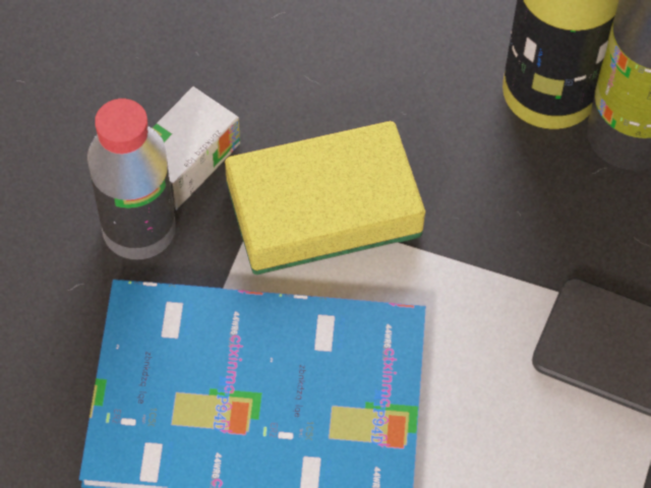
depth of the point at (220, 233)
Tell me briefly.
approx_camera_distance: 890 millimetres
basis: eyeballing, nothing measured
Estimated at 1141 millimetres.
